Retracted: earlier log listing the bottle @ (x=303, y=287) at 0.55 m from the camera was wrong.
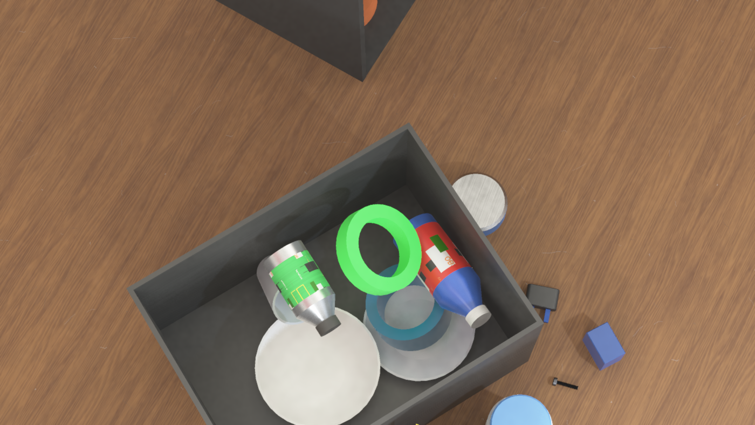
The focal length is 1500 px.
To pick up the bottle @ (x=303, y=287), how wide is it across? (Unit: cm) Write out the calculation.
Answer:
Depth ≈ 184.8 cm
Opposite edges: (286, 302), (324, 278)
Size in the image = sqrt((324 - 286)^2 + (302 - 278)^2) = 45 px
Physical size = depth * size in the image / focal length = 184.8 * 45 / 1500 = 5.5 cm
